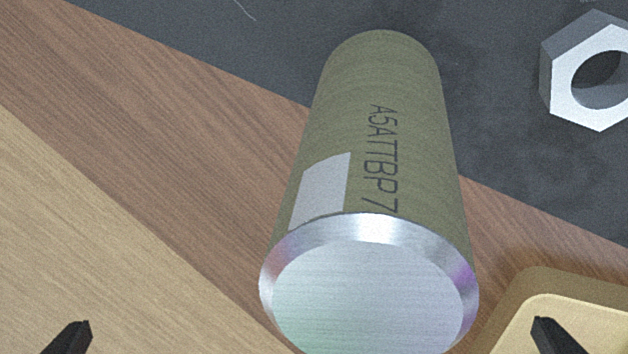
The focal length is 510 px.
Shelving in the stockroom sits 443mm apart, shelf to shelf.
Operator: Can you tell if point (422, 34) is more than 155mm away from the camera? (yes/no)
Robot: yes
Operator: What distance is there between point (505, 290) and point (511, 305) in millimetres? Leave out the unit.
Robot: 13
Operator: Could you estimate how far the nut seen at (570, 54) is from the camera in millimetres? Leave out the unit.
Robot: 193
